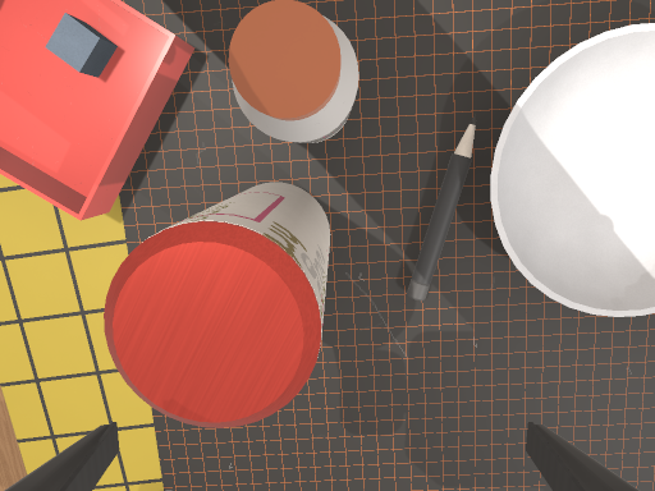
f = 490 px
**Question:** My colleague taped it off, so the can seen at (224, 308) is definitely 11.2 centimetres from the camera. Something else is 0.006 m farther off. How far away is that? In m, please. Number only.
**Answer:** 0.118

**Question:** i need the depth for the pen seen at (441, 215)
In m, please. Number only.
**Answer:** 0.231

